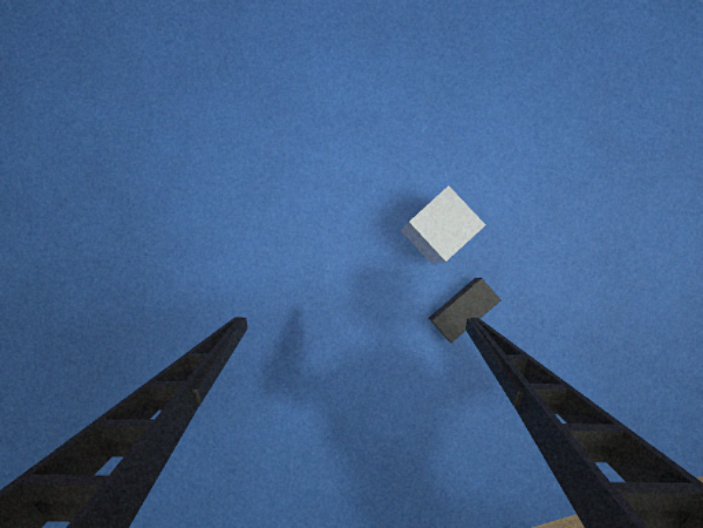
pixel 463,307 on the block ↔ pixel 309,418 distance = 14 centimetres
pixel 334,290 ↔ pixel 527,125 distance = 20 centimetres
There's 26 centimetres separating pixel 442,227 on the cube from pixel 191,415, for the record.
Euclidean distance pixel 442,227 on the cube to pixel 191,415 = 26 centimetres
